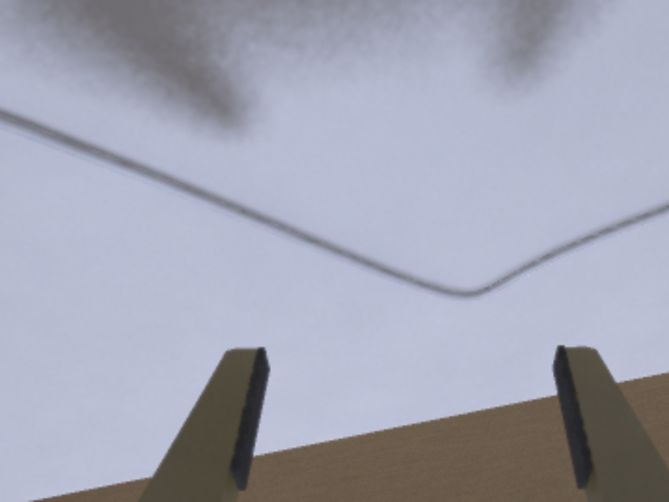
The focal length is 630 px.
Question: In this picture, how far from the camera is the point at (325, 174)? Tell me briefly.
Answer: Looks like 0.185 m.

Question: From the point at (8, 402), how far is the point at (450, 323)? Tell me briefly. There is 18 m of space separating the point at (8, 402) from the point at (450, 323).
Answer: About 0.177 m, going by the photo. Is 18 m a typo?

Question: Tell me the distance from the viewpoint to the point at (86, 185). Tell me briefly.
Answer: Close to 0.179 m.

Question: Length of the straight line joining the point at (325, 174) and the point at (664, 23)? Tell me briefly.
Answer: I get 0.099 m.

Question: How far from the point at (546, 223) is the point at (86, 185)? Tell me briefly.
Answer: The distance is about 0.144 m.

